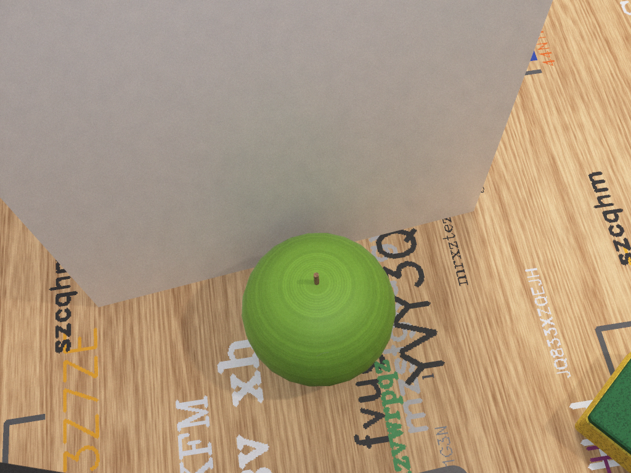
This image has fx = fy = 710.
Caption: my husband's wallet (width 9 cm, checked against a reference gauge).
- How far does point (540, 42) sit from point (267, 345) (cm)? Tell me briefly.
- About 30.6 cm, straight-line.
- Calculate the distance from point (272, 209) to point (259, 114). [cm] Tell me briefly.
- roughly 8.6 cm
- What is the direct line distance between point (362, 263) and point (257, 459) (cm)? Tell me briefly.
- It's about 12.4 cm.
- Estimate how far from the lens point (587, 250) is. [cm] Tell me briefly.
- Approximately 43.4 cm.
